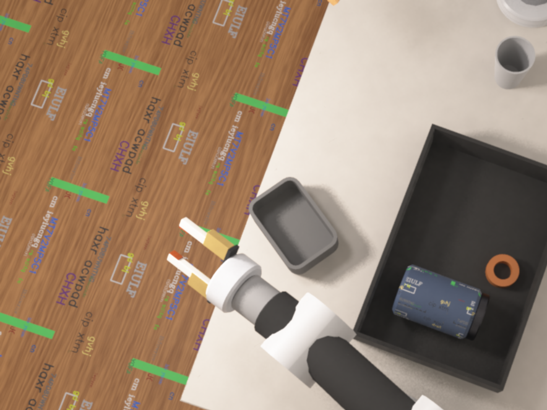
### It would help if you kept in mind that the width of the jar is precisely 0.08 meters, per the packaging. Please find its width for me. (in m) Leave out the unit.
0.08

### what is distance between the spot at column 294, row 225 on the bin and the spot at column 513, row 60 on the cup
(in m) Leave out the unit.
0.45

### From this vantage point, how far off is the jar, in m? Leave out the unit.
1.45

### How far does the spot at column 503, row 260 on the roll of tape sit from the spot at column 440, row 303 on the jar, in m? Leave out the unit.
0.14

